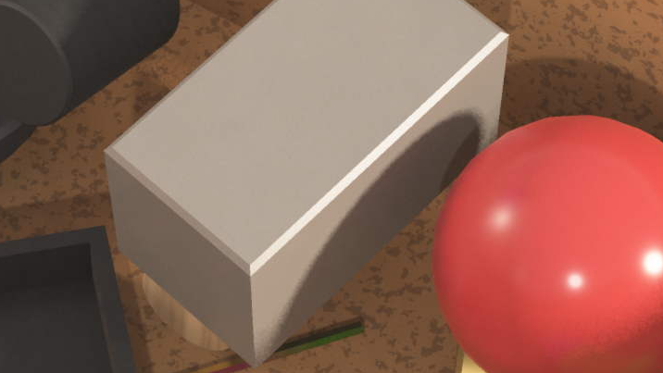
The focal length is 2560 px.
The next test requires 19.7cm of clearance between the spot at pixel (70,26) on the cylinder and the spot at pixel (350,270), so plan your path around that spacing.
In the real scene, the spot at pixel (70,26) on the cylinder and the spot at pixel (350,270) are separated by 9cm, point to point.
